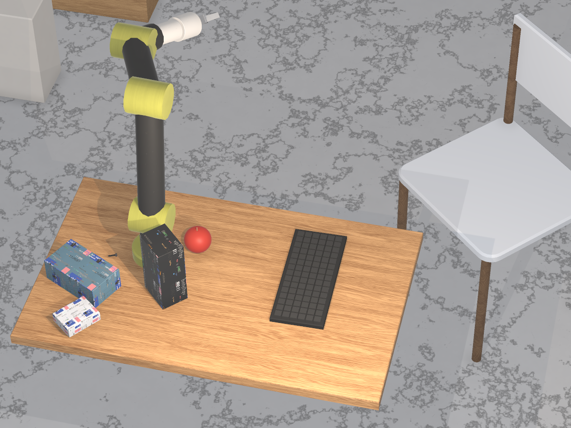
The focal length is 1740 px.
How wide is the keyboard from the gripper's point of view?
~13 cm
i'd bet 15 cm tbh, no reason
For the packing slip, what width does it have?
~13 cm
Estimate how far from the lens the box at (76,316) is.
~411 cm
